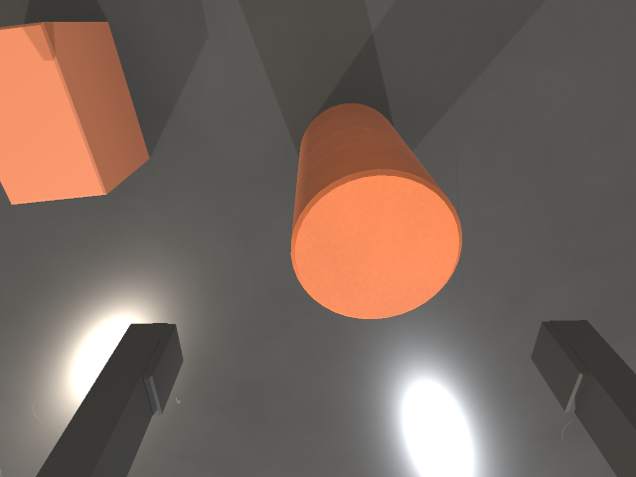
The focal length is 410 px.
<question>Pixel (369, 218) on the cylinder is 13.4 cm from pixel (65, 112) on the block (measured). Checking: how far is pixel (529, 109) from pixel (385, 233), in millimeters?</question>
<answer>151 millimetres</answer>
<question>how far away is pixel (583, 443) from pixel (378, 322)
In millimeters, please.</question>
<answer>232 millimetres</answer>
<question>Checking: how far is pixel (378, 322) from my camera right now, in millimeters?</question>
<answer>294 millimetres</answer>
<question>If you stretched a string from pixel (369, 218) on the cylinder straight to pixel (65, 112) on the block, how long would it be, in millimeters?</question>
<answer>134 millimetres</answer>
